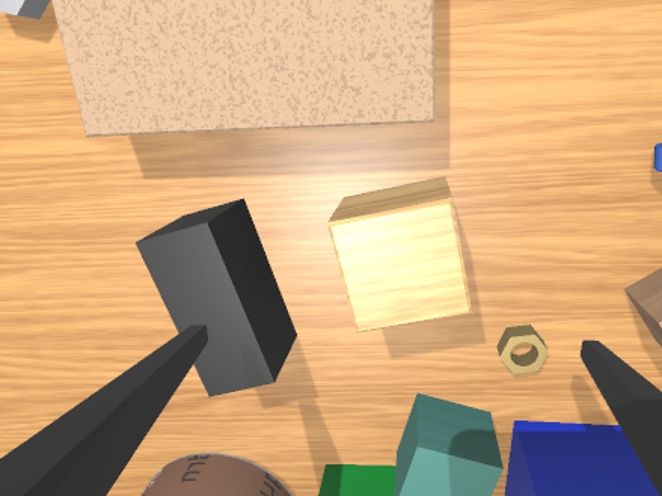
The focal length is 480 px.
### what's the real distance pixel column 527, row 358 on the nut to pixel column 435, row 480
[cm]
approximately 5.8 cm

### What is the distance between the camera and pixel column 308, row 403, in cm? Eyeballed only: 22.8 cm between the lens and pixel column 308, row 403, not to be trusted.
approximately 20.8 cm

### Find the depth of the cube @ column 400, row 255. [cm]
approximately 14.1 cm

